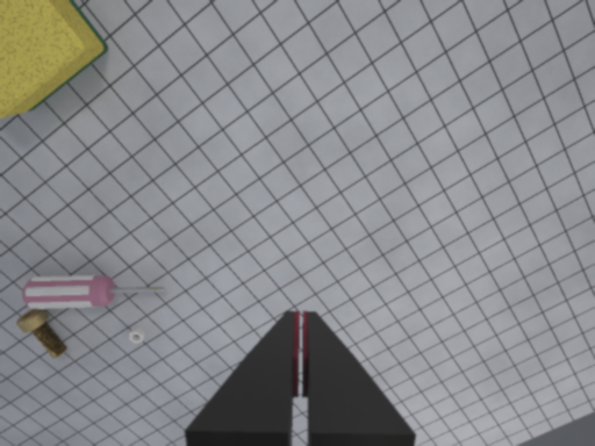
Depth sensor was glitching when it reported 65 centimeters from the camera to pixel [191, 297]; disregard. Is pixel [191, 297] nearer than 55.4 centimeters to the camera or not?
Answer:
Yes
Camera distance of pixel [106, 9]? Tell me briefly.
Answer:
Somewhere near 21.9 centimeters.
